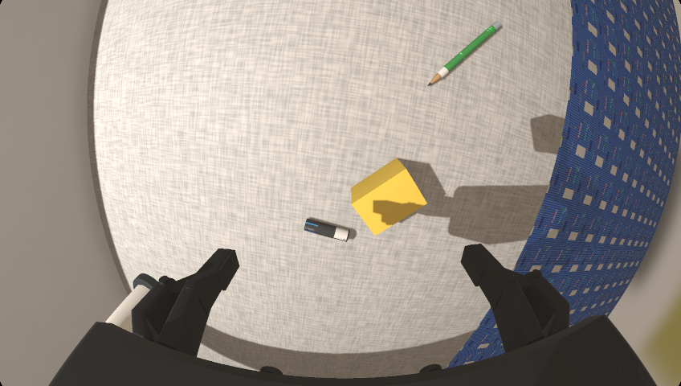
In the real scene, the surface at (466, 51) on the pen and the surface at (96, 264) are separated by 27.3 inches, point to point.
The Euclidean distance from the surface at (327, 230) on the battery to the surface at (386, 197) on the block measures 3.3 inches.
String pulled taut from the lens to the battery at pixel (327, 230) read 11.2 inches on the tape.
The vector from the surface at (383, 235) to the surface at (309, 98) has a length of 7.3 inches.
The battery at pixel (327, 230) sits 11.2 inches from the camera.
